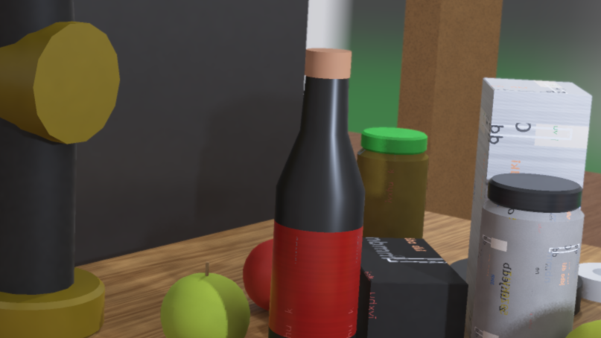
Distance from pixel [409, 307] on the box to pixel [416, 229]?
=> ~7.5 inches
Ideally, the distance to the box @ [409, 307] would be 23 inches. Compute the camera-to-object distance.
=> ~33.7 inches
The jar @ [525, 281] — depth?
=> ~31.7 inches
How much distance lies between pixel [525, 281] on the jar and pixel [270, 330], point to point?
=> ~6.8 inches
